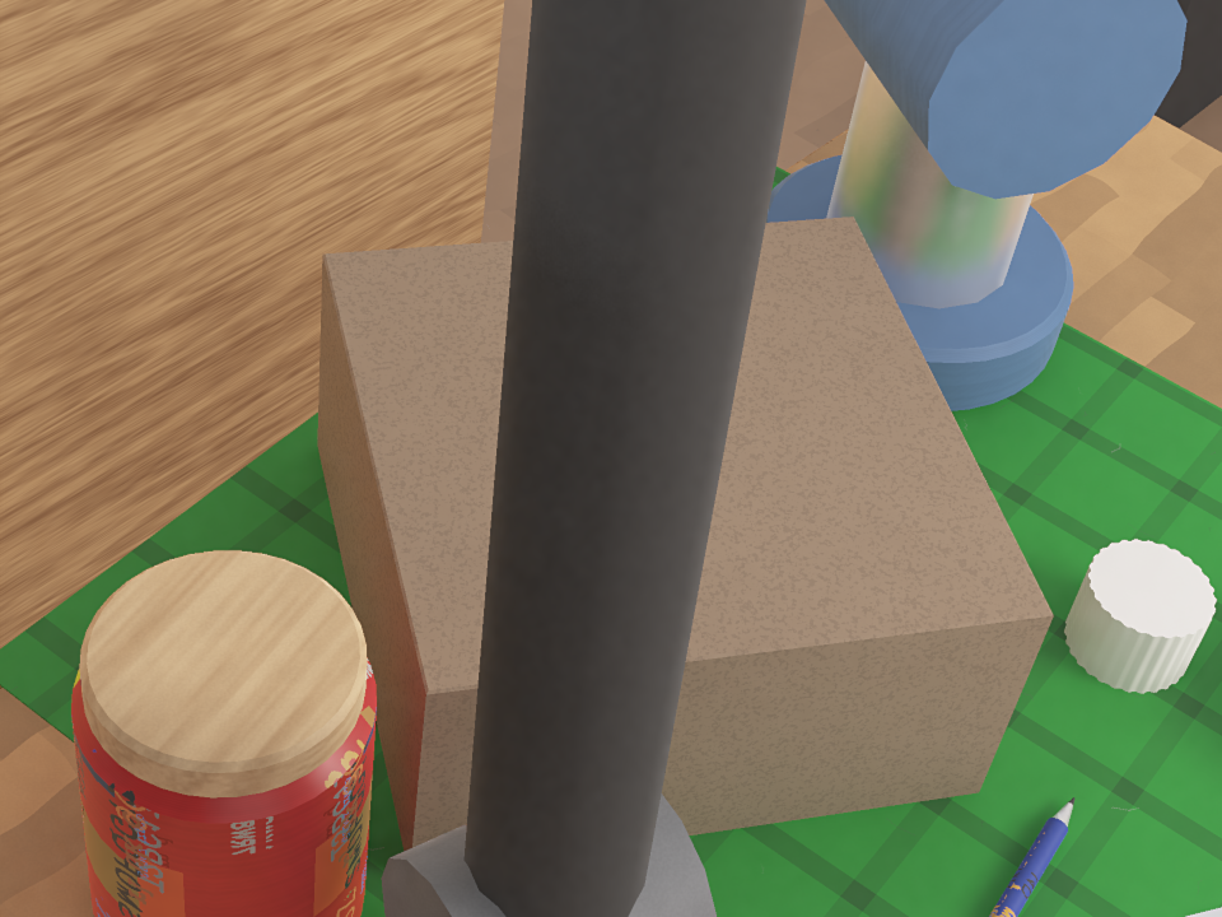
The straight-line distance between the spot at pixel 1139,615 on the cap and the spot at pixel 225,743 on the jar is 348 mm.
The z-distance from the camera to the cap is 737 mm.
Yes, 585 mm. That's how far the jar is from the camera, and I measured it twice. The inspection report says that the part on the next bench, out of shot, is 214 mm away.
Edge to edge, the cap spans 48 mm.
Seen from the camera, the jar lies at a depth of 585 mm.
